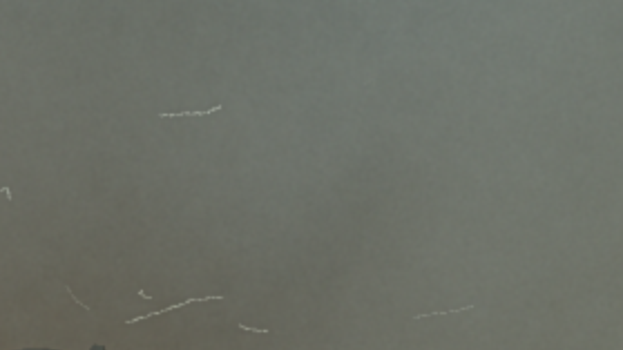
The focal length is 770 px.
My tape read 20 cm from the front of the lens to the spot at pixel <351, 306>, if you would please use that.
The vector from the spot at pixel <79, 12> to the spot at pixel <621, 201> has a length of 12.6 cm.
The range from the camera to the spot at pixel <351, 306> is 20 cm.
